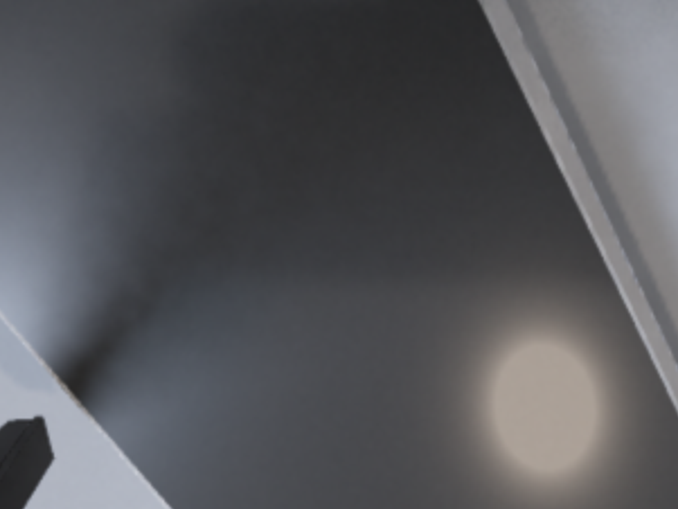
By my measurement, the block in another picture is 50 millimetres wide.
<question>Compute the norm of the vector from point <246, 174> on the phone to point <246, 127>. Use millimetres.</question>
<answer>5 millimetres</answer>
